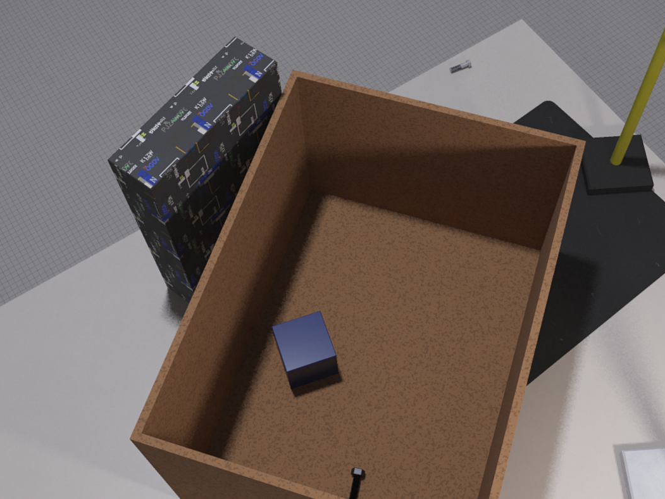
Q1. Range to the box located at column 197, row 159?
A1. ~84.9cm.

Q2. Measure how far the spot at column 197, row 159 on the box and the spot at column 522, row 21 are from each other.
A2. ~58.4cm.

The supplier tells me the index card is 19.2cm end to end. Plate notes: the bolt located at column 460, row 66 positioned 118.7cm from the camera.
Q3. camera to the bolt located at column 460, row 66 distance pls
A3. 118.7cm.

